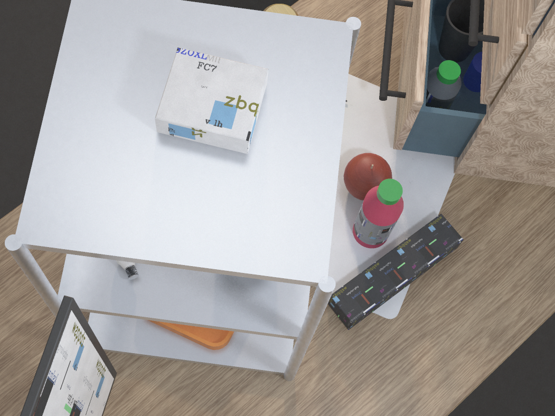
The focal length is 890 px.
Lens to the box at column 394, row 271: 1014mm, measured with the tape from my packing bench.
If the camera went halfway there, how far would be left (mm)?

507

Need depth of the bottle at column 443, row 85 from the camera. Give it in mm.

1045

